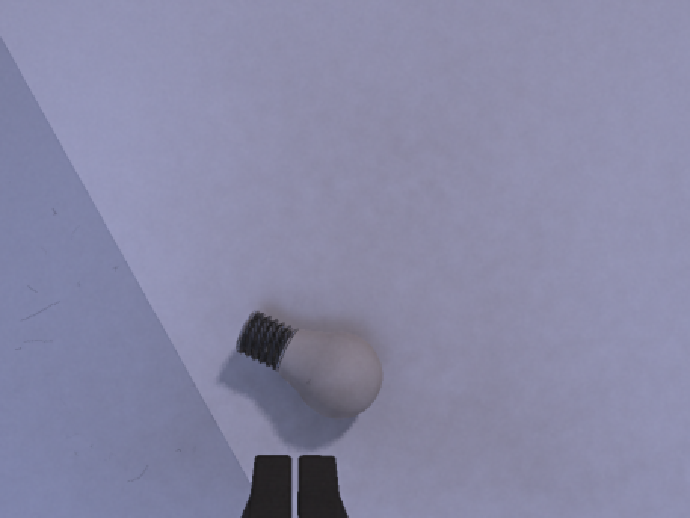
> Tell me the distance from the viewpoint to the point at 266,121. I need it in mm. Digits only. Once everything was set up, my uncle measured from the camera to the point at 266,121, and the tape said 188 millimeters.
188
